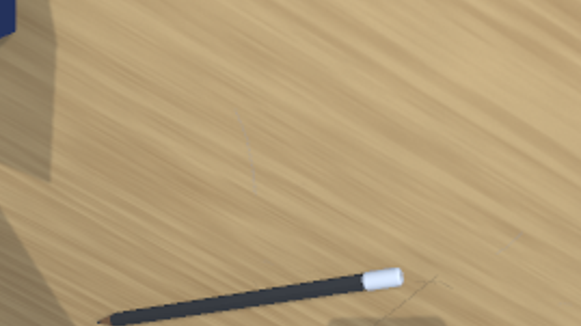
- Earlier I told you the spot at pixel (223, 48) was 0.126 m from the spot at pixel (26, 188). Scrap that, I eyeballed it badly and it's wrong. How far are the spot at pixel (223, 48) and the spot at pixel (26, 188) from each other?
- Roughly 0.109 m.
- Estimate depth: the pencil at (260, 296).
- Depth: 0.217 m.
